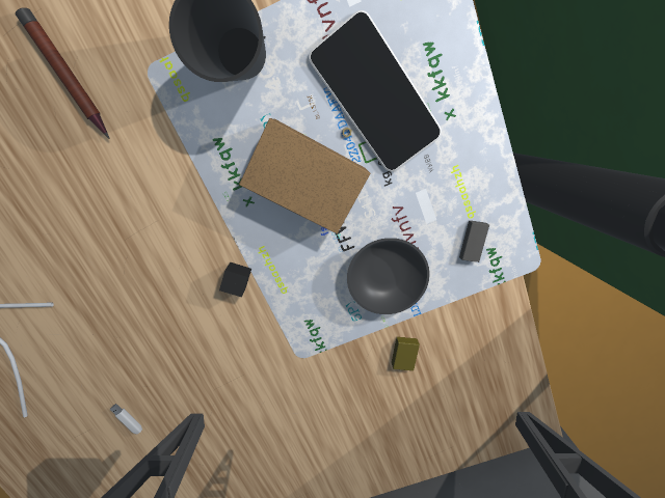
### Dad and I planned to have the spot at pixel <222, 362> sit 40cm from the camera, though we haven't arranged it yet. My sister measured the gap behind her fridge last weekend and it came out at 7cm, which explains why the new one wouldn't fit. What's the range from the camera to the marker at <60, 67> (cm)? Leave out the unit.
39

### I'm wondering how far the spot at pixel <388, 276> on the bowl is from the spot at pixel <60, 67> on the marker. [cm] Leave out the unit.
42

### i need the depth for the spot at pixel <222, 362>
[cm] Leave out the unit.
52

